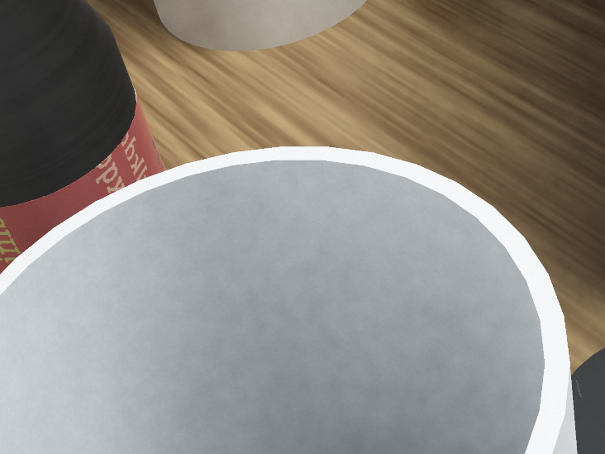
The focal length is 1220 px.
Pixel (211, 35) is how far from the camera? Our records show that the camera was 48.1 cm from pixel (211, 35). 48.1 cm.
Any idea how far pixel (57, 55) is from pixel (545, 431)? 14.4 cm.
